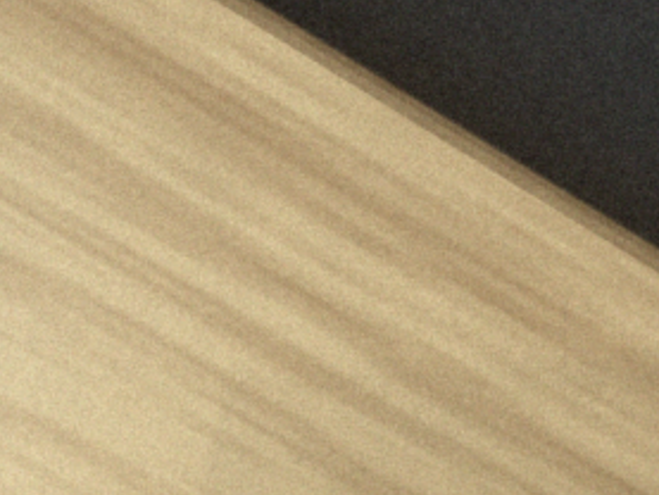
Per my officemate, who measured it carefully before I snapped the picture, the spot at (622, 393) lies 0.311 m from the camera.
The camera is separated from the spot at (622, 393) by 0.311 m.
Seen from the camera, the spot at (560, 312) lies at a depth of 0.308 m.
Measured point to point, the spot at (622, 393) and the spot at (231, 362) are 0.097 m apart.
